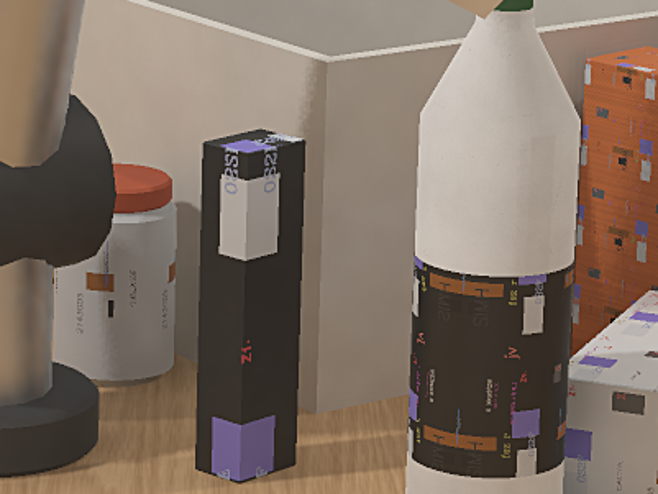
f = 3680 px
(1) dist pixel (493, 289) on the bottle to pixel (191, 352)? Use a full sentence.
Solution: Measured point to point, pixel (493, 289) on the bottle and pixel (191, 352) are 0.4 m apart.
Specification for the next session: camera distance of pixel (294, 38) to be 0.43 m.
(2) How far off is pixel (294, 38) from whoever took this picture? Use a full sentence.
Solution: The camera is separated from pixel (294, 38) by 2.55 m.
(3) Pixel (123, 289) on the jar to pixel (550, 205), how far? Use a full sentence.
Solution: From pixel (123, 289) on the jar to pixel (550, 205) it is 0.37 m.
